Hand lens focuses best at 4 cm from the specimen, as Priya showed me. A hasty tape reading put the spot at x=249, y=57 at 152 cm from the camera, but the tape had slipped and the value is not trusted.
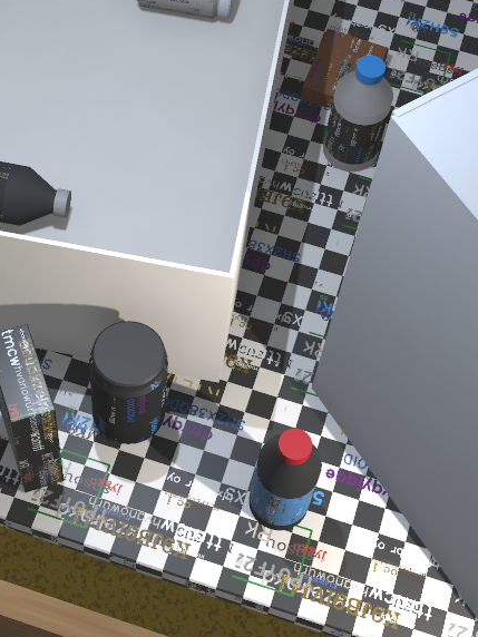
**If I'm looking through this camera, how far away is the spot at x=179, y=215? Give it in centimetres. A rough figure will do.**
Roughly 144 cm from the viewpoint.

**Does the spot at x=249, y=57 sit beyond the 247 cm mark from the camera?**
no

